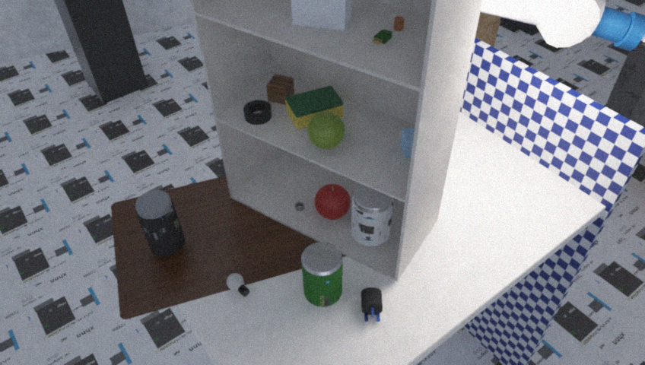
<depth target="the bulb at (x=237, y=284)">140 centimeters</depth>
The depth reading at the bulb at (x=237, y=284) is 140 centimeters.
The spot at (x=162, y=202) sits 140.7 centimeters from the camera.
